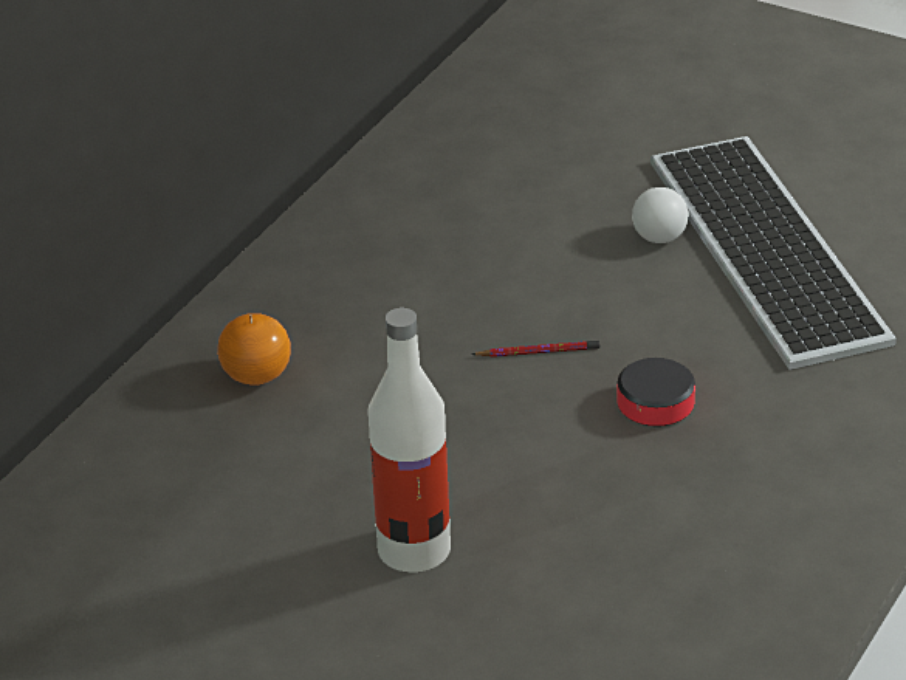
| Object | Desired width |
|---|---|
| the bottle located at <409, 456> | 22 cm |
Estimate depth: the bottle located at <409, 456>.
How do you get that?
Physical size ≈ 7.3 cm
Edges: (371, 441), (445, 438)
Size in the image = √((445 − 371)² + (441 − 438)²) = 74 px
Focal length ≈ 2510 px
Depth = focal length × physical size ÷ size in the image = 2510 × 7.3 ÷ 74 = 247.6 cm
